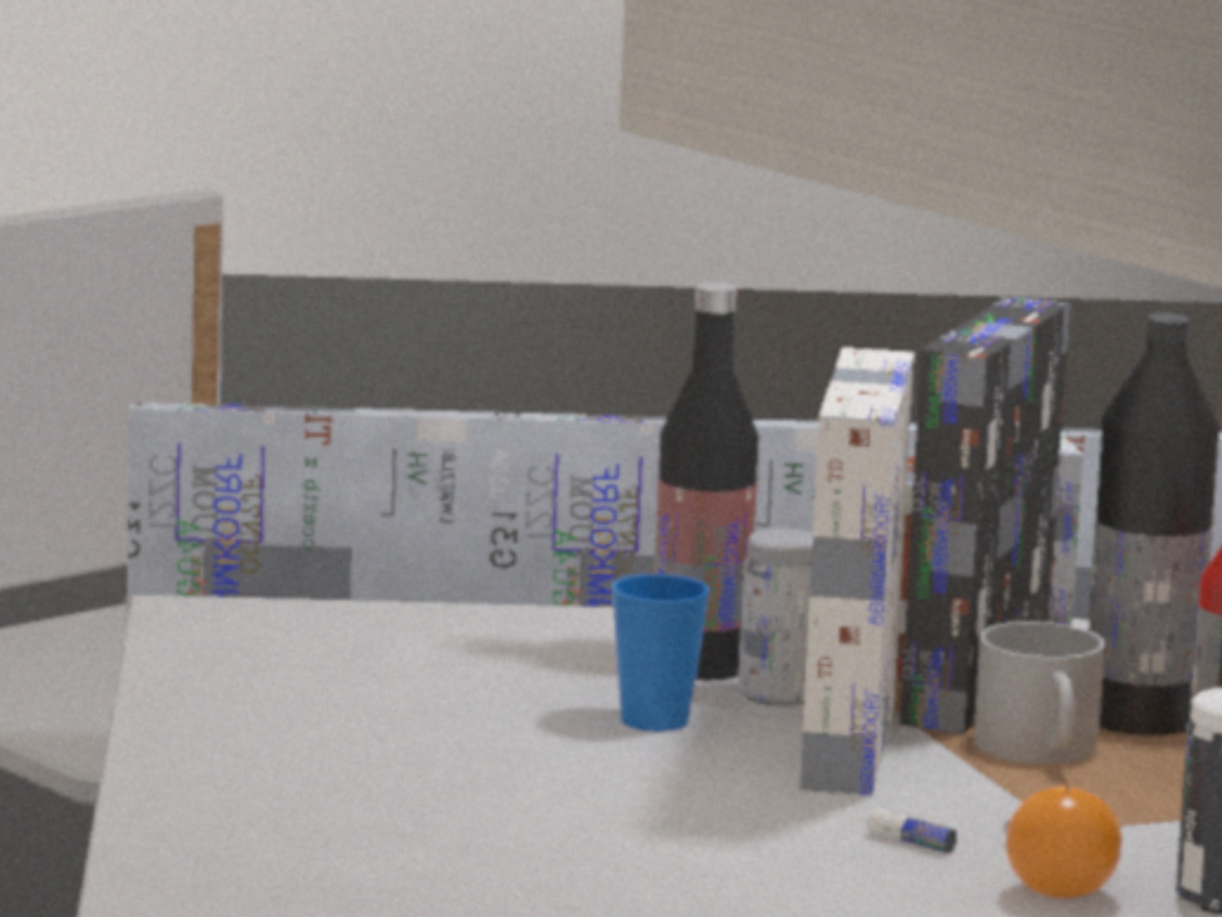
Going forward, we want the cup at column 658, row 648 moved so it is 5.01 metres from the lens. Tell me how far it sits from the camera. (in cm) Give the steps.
Real size ≈ 12.0 cm
Edges: (660, 575), (660, 731)
Size in the image = 731 - 575 = 156 px
Focal length ≈ 5300 px
Distance = focal length * real size / size in the image = 5300 * 12.0 / 156 = 407.7 cm
